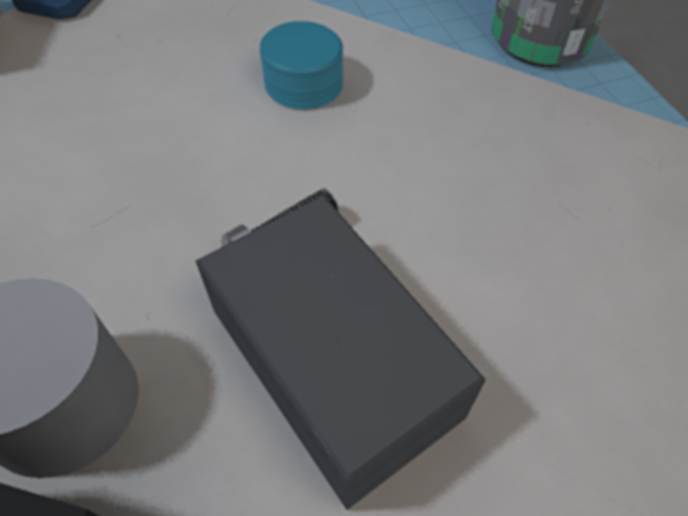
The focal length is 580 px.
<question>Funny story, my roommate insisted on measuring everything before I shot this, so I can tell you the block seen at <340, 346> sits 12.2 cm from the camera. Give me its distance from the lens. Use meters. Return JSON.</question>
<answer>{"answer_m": 0.122}</answer>
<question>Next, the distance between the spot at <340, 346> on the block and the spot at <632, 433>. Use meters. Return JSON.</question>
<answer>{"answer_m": 0.077}</answer>
